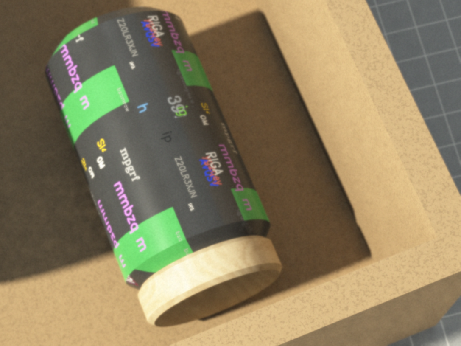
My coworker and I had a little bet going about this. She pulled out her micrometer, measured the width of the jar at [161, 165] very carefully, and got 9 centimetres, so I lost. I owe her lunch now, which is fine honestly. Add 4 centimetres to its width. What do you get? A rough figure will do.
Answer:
13 centimetres
